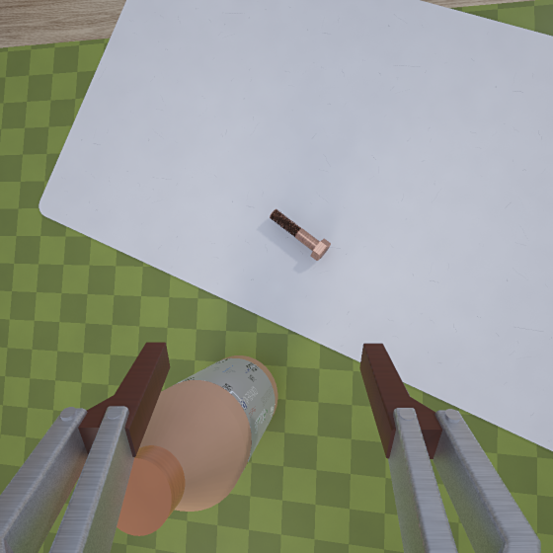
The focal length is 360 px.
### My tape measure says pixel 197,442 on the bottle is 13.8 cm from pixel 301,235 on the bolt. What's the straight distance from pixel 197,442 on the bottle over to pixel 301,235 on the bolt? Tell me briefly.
According to the information above, 13.8 cm.

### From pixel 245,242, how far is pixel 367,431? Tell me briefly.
I get 14.6 cm.

